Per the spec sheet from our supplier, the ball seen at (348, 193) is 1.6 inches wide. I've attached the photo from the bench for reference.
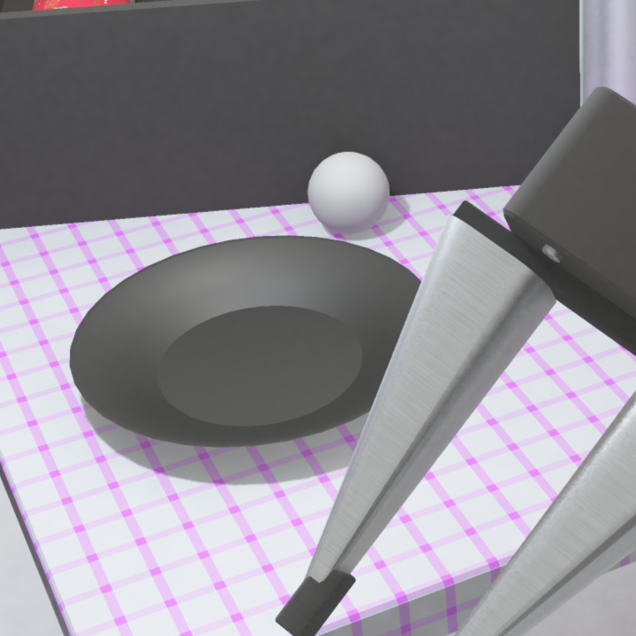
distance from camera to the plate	30.1 inches
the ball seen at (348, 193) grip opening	1.6 inches
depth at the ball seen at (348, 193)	32.3 inches
